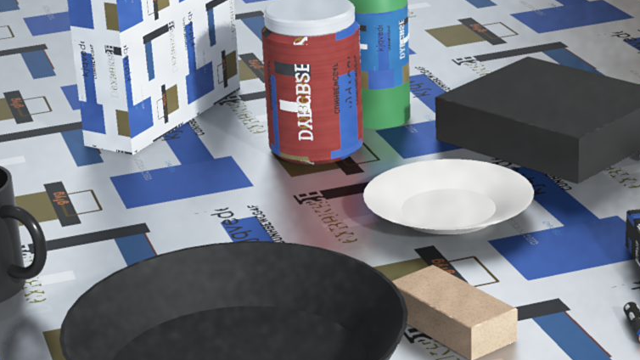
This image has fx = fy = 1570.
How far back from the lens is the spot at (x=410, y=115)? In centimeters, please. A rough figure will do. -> About 153 centimetres from the camera.
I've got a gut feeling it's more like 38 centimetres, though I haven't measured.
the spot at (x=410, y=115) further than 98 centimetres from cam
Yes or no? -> yes
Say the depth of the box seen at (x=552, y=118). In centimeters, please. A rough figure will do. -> I'd say 139 centimetres.
